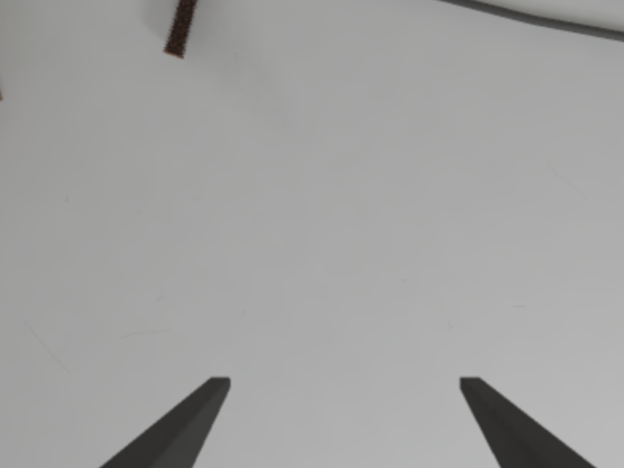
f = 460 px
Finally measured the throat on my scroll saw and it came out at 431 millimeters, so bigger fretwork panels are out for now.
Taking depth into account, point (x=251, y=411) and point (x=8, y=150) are 196 millimeters apart.
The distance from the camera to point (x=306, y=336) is 222 millimeters.
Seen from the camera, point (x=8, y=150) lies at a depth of 258 millimeters.
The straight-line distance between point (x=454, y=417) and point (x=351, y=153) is 127 millimeters.
